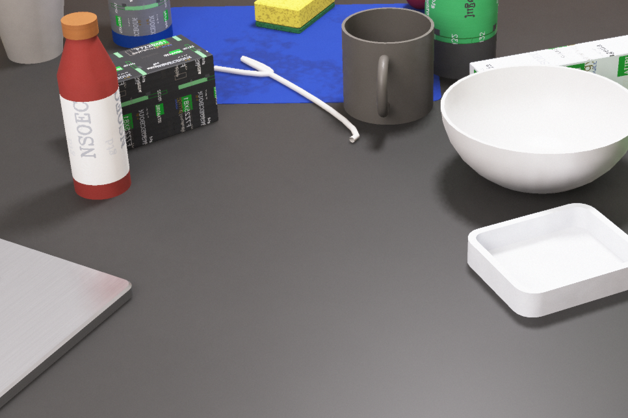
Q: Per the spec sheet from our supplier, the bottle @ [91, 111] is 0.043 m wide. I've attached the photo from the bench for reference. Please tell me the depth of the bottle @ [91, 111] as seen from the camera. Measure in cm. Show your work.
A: Actual size ~ 4.3 cm (from the question)
Endpoints: (62, 110), (120, 101)
Size in pixels = sqrt((120 - 62)**2 + (110 - 101)**2) = 59 px
Focal length ~ 1210 px
Distance = focal length * actual size / size in pixels = 1210 * 4.3 / 59 = 88.2 cm
